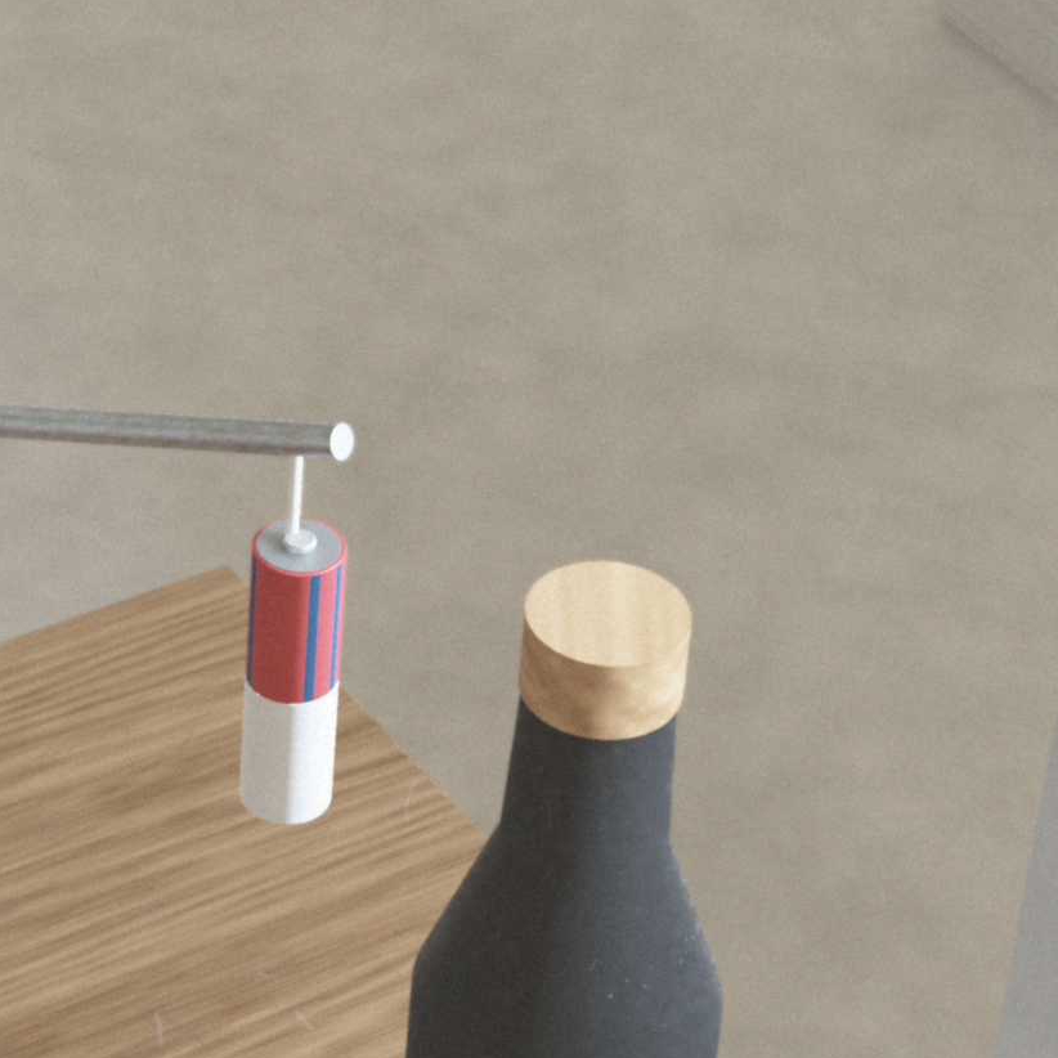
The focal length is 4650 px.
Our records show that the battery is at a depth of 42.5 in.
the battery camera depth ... 42.5 in
